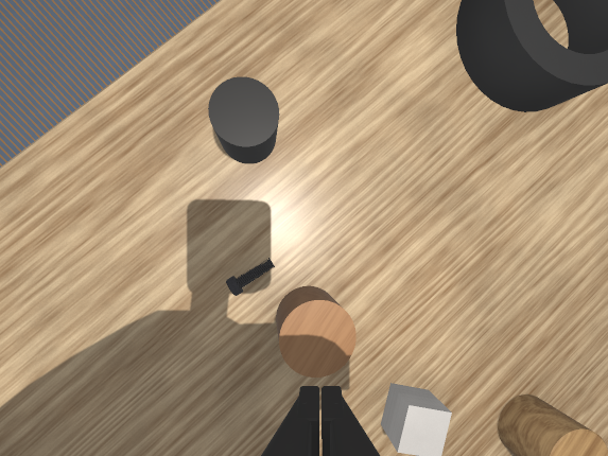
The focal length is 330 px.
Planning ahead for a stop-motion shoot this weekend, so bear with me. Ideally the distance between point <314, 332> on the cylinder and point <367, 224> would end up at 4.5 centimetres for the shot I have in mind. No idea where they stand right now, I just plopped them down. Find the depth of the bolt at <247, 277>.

Approximately 21.4 centimetres.

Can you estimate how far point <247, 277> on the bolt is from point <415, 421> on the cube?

Roughly 14.1 centimetres in a straight line.

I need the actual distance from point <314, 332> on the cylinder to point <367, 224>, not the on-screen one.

Looks like 8.8 centimetres.

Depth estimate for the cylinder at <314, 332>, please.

Somewhere near 18.3 centimetres.

